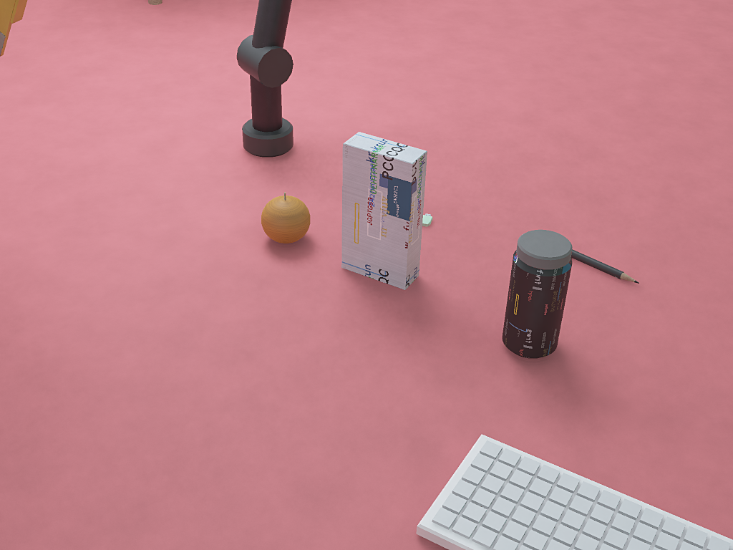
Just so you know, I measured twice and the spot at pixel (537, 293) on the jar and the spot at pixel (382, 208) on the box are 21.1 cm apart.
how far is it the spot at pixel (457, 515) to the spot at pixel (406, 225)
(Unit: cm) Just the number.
36
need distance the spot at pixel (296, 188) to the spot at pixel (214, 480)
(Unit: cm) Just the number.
53.7
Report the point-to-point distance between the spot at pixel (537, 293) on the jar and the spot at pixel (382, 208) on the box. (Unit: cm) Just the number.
21.1
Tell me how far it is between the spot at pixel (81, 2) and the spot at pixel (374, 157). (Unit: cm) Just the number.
112.2
